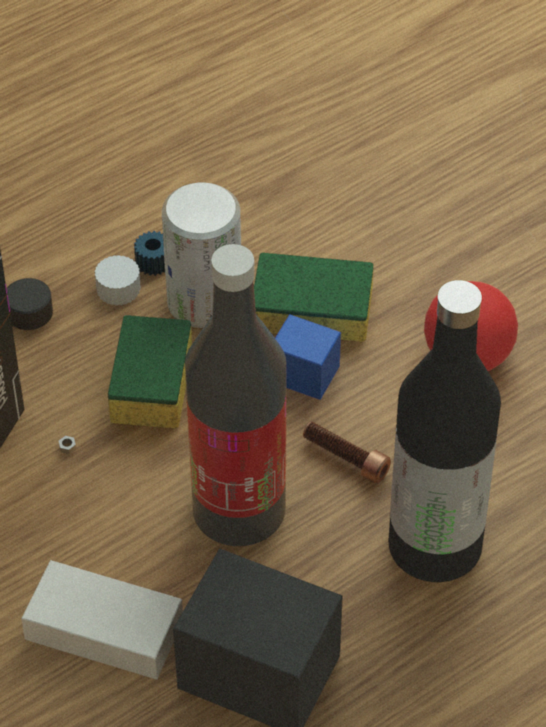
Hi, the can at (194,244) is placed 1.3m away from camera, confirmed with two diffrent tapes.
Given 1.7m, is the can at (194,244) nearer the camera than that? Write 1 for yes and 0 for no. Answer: 1
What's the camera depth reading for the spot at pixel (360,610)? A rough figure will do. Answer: 1.2m
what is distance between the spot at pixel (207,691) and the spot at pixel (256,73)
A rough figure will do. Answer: 0.5m
